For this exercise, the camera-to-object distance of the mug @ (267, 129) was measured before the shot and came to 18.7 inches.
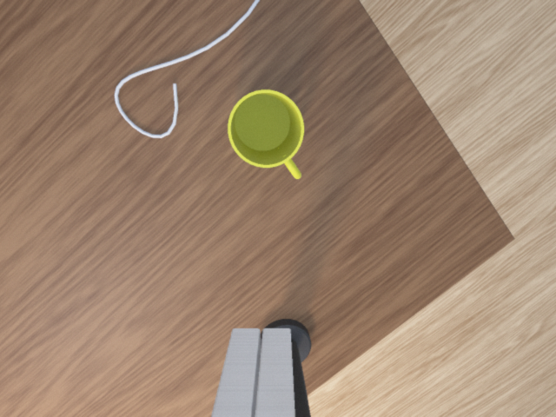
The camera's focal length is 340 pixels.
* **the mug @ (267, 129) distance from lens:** 18.7 inches
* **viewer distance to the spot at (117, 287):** 21.1 inches
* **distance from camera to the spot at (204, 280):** 21.4 inches
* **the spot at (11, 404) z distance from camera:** 23 inches
